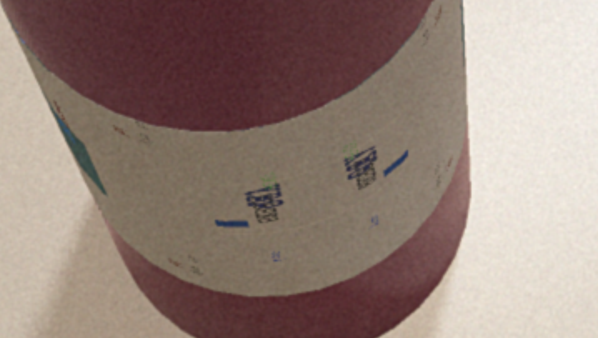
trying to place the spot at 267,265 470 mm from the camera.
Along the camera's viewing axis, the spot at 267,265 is 397 mm out.
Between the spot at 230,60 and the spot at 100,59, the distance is 16 mm.
